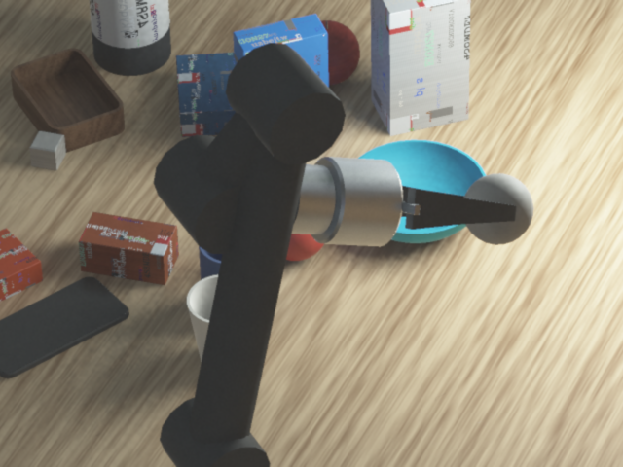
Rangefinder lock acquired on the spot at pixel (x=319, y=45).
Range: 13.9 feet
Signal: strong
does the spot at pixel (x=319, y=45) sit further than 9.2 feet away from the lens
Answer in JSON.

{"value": true}

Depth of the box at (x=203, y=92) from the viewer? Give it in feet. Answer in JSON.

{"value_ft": 14.4}

